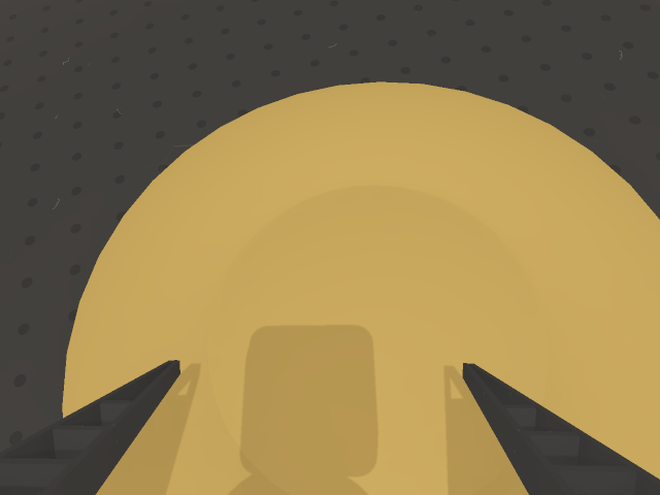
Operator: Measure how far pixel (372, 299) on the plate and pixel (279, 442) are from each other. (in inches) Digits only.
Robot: 2.3
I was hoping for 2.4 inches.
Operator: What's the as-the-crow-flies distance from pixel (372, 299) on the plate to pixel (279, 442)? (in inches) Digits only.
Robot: 2.3
